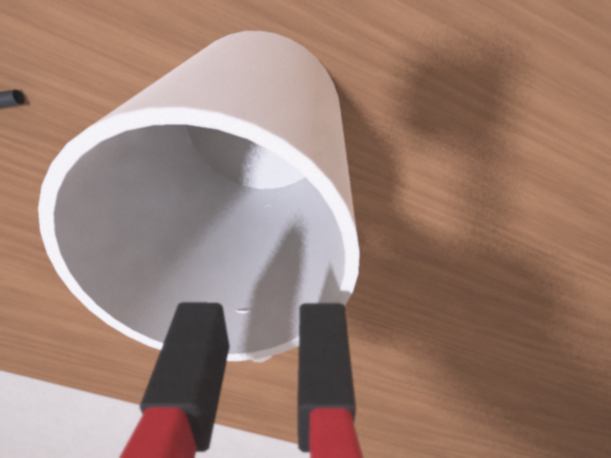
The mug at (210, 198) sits 6.6 inches from the camera.
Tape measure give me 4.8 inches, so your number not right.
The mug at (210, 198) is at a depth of 4.8 inches.
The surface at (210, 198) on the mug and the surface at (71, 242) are 2.2 inches apart.
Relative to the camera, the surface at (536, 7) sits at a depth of 4.2 inches.
